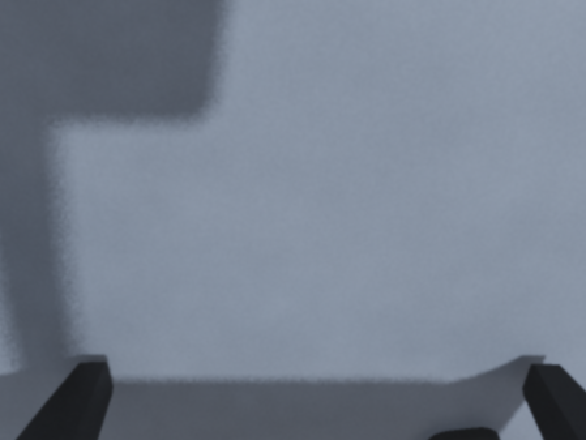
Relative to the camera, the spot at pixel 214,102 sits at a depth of 4 inches.
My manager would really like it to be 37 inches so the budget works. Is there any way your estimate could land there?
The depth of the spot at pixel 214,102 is 4 inches.
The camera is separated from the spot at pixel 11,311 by 5 inches.
